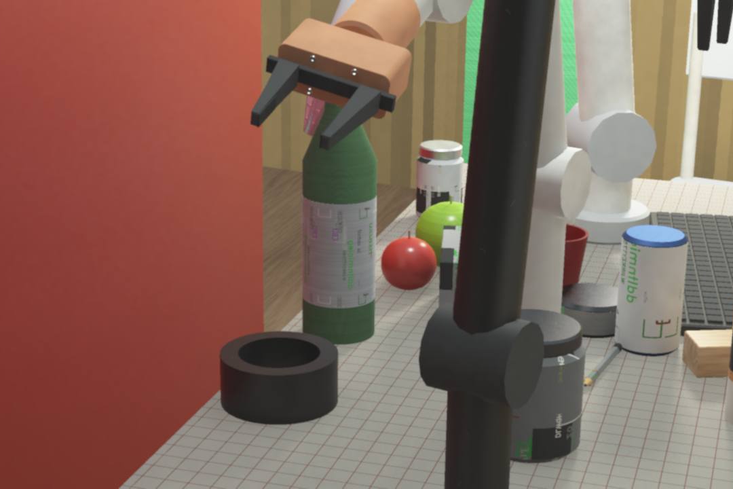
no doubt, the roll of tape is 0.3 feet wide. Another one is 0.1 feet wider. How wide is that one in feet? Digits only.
0.4
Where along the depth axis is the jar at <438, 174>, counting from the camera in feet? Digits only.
5.2
